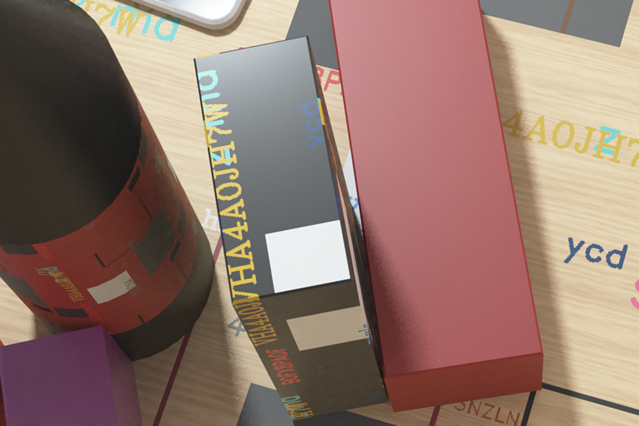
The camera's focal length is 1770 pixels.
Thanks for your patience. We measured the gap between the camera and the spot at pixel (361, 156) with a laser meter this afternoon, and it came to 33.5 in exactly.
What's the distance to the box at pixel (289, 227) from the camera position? Roughly 27.6 in.
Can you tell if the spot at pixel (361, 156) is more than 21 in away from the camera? Yes.
